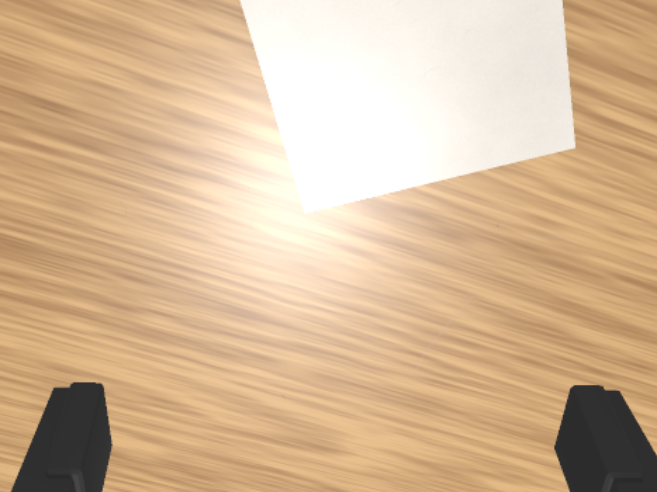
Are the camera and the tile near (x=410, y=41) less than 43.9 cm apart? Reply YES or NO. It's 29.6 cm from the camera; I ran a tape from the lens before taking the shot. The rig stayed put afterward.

YES

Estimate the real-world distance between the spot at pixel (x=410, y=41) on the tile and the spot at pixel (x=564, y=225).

10.7 cm

